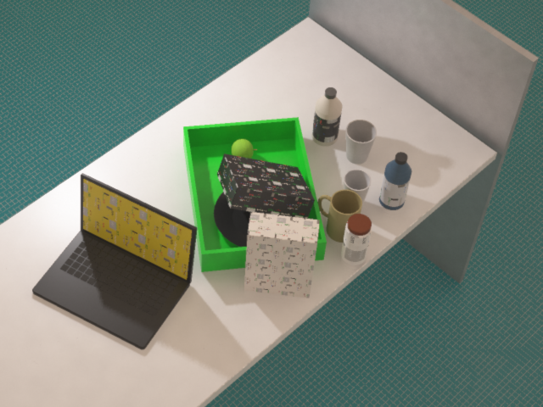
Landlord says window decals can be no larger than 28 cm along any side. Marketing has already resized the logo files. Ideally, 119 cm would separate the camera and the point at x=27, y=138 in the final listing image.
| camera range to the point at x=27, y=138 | 377 cm. |
